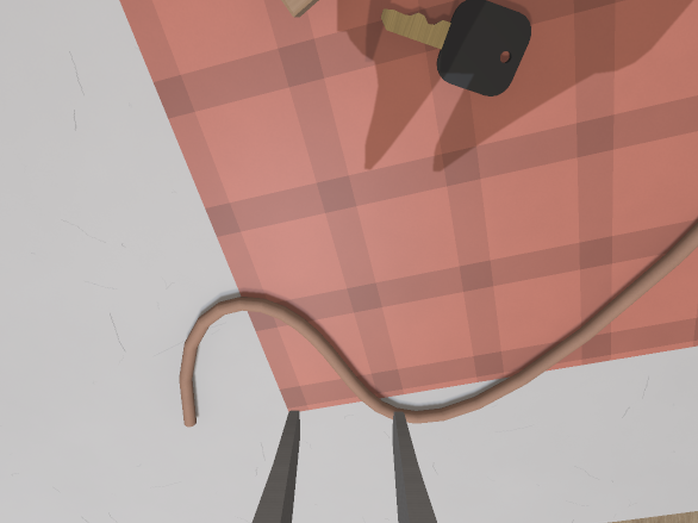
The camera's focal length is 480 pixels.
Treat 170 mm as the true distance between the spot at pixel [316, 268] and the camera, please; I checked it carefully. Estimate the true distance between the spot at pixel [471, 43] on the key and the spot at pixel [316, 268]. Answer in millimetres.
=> 86 mm.
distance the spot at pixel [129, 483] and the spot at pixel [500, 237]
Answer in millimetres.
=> 205 mm.
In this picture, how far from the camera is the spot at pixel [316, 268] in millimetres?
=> 170 mm.
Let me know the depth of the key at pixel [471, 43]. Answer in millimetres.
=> 133 mm.
